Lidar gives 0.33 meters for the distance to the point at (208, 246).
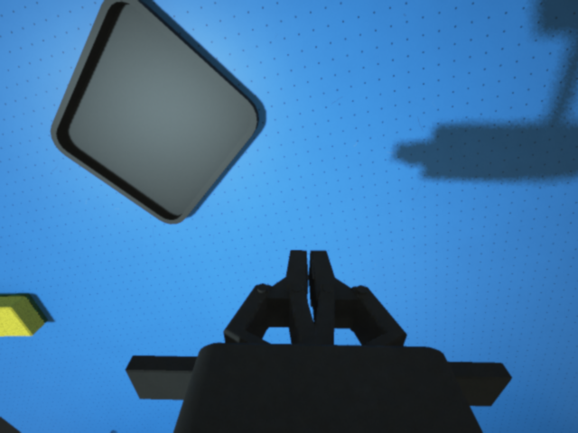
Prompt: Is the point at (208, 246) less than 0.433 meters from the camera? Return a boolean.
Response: true

